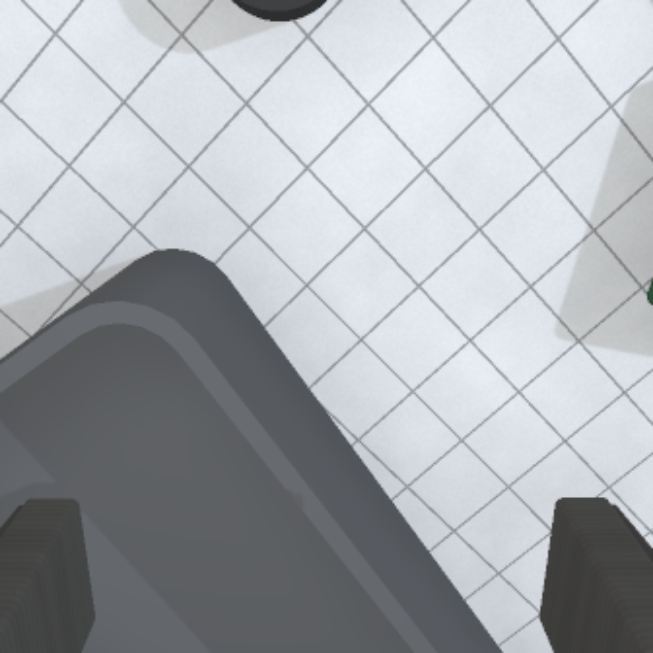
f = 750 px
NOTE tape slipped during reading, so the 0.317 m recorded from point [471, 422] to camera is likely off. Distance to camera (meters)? 0.232 m or so.
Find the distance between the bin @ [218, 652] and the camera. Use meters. 0.249 m.
